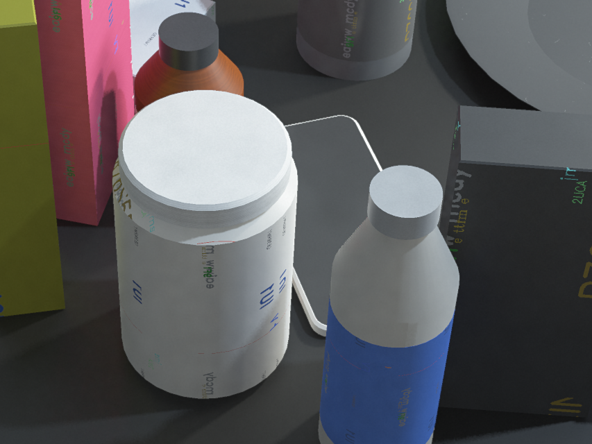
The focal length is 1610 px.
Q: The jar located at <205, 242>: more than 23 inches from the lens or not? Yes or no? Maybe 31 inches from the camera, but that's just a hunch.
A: yes
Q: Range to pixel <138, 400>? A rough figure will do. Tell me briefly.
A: Around 31 inches.
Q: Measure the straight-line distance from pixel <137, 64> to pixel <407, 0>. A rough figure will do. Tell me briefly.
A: roughly 6 inches
